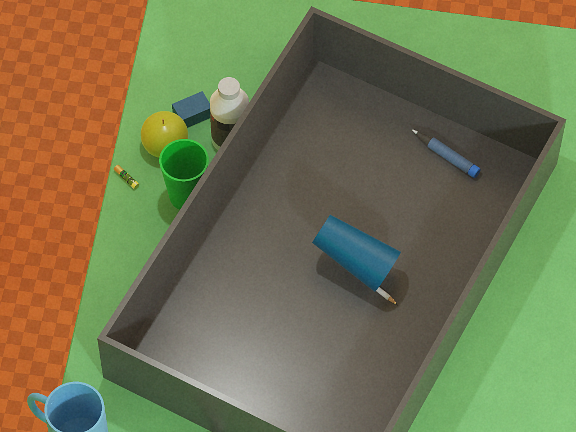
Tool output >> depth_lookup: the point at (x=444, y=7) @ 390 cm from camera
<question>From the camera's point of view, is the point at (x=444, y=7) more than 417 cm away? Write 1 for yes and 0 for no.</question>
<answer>0</answer>
